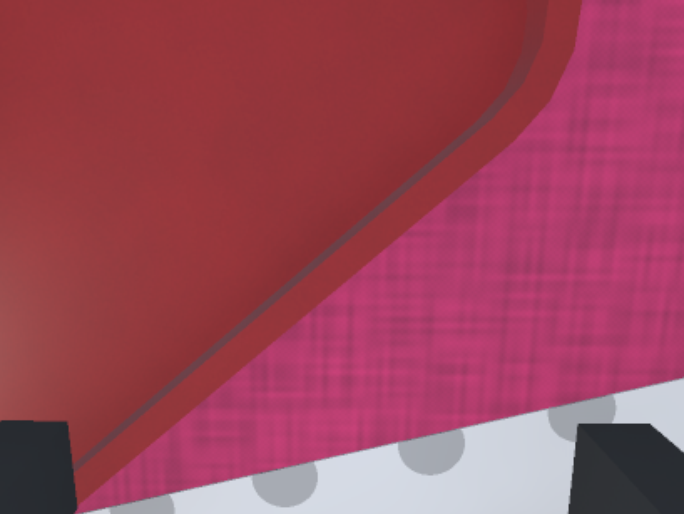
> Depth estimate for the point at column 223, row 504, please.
5 in.
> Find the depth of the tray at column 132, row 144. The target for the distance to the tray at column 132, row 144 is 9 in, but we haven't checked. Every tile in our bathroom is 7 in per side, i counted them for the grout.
5 in.
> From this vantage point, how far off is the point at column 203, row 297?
5 in.
